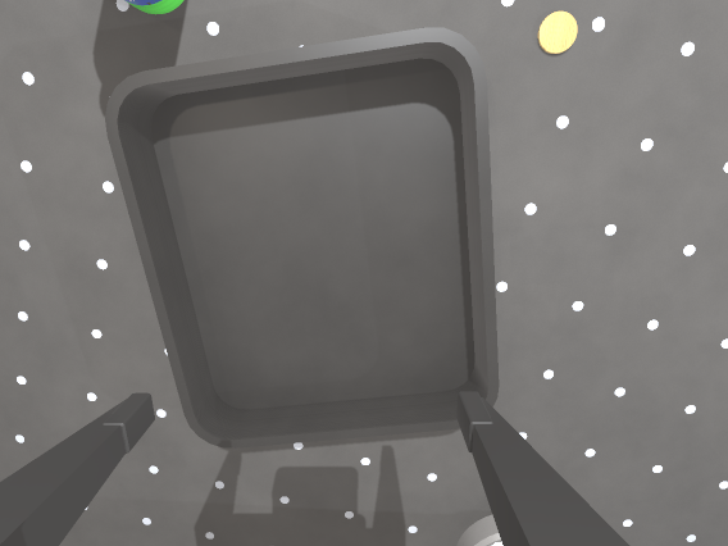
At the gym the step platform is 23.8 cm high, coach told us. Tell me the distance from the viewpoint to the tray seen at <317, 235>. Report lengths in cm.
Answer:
around 27.3 cm
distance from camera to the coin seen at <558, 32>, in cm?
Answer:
around 24 cm
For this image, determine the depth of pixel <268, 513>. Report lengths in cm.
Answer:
around 33.8 cm
